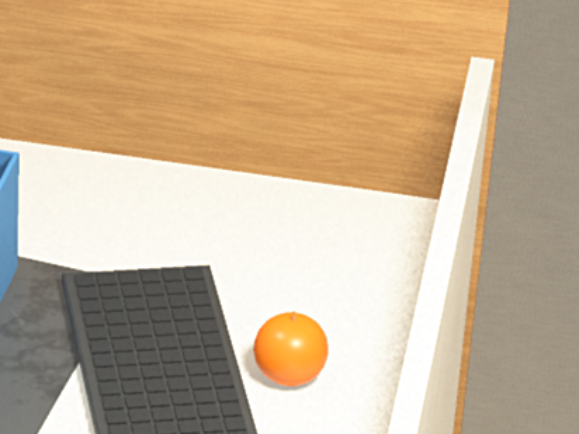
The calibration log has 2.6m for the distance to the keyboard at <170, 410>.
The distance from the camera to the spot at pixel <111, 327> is 2.68m.
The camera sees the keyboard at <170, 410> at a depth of 2.6m.
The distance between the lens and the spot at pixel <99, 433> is 2.58m.
